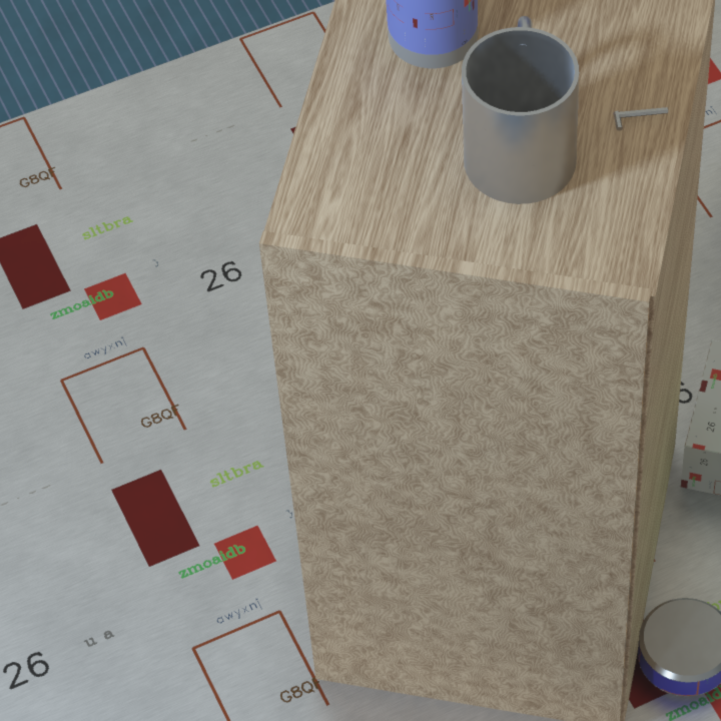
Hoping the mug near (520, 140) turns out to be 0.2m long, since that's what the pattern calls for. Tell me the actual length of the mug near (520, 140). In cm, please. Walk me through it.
Depth ≈ 183.0 cm
Edge pixels: (520, 18), (520, 203)
Span in the image = 203 - 18 = 185 px
Focal length ≈ 2620 px
Actual span = depth · span in the image / focal length = 183.0 · 185 / 2620 = 12.9 cm
